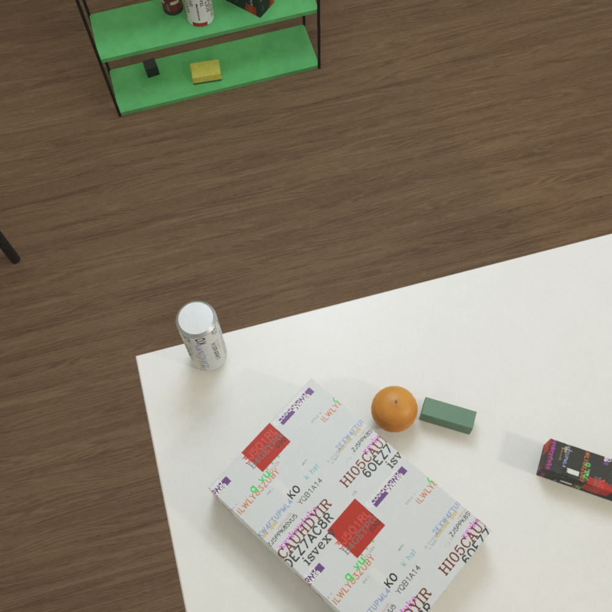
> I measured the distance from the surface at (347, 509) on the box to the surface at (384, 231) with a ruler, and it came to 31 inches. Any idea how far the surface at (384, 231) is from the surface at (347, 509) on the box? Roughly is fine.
31 inches.
